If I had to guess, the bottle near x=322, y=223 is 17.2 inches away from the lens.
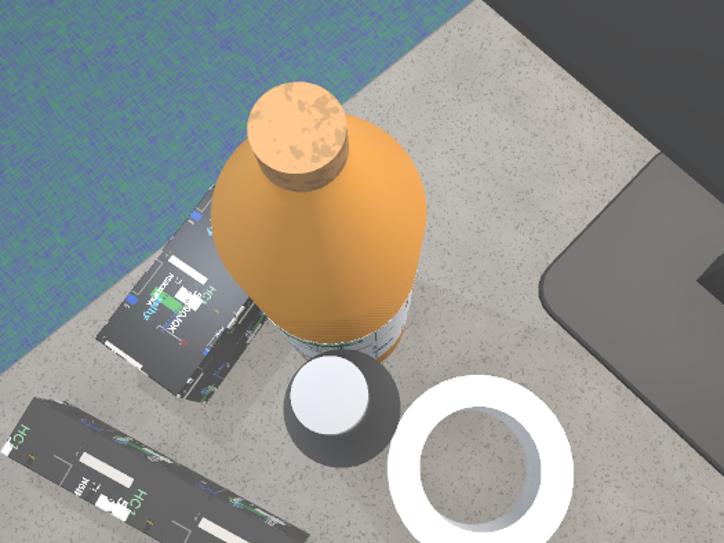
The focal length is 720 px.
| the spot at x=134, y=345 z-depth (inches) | 17.4 |
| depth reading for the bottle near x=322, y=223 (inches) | 9.7 |
